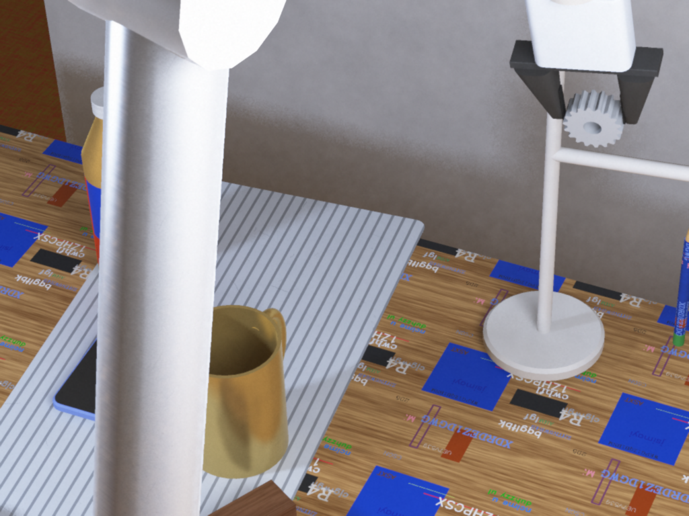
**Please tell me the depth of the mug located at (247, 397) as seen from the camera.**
145 centimetres

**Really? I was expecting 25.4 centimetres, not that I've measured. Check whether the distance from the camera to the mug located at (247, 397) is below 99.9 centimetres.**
No

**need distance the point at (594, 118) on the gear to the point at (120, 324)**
43.4 centimetres

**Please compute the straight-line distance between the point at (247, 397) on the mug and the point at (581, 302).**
33.5 centimetres

